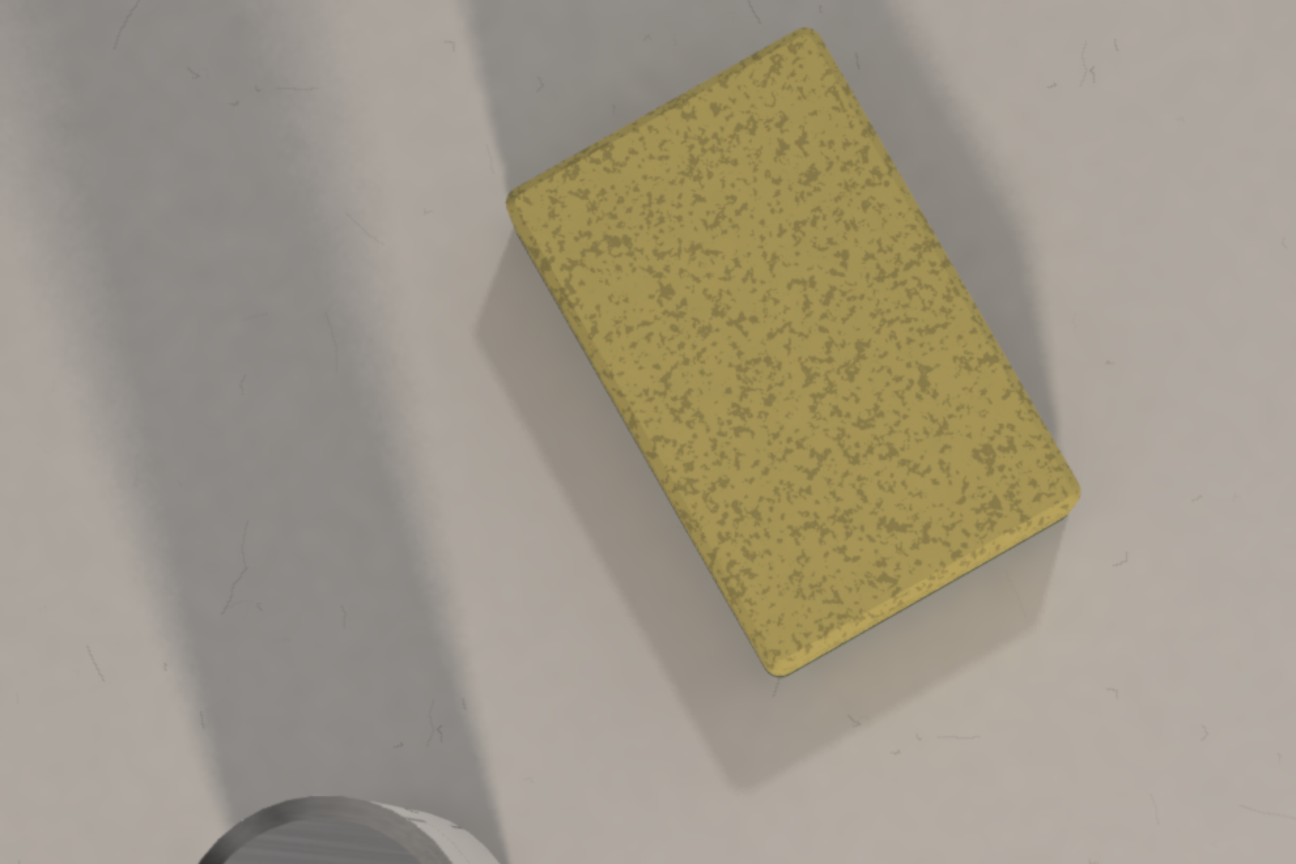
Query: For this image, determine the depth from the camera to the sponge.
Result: It's 817 mm away.
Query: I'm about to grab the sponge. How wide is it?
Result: The sponge: about 72 mm.
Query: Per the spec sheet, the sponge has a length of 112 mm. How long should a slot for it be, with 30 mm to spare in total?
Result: That comes to 142 mm.
